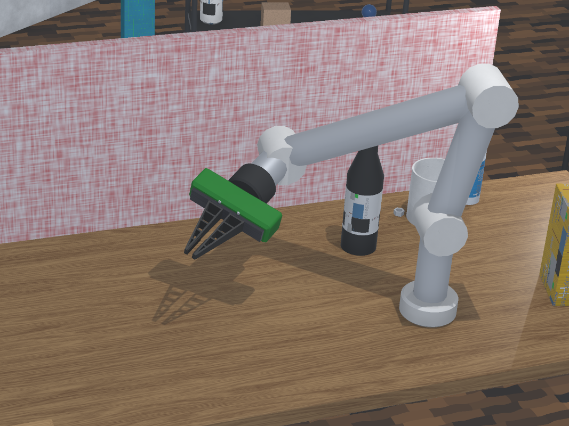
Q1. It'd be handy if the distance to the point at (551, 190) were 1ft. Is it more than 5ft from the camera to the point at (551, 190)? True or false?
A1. true

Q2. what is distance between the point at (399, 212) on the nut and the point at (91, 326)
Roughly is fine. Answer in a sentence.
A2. The segment joining the point at (399, 212) on the nut and the point at (91, 326) has a length of 2ft.

